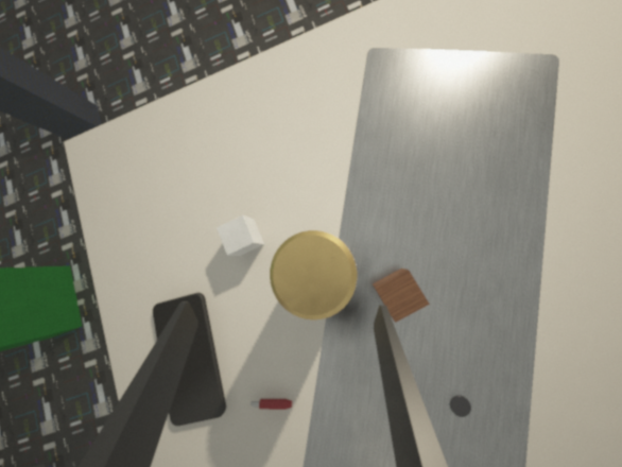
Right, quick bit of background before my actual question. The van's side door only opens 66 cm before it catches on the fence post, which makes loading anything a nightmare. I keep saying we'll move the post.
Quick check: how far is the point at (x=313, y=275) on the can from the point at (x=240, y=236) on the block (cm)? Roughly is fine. 14
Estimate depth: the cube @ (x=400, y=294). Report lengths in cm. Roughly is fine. 26
